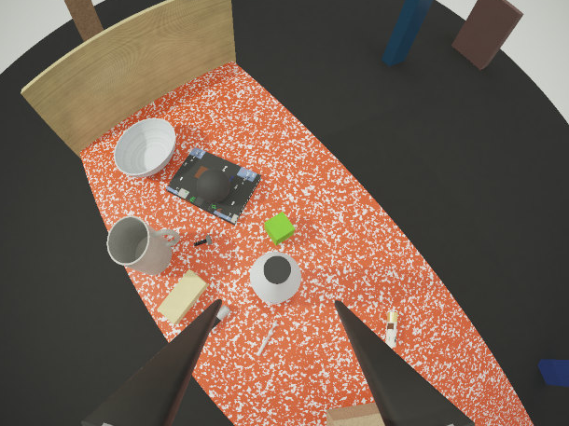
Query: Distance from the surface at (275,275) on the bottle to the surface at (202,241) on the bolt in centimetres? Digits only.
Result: 26
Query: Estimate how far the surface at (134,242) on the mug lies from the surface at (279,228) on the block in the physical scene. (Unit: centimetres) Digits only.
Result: 29
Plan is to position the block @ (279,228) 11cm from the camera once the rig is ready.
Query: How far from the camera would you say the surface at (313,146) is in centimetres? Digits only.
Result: 60
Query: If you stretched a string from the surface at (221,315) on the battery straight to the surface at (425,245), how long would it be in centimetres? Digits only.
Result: 124
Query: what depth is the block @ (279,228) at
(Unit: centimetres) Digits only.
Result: 48
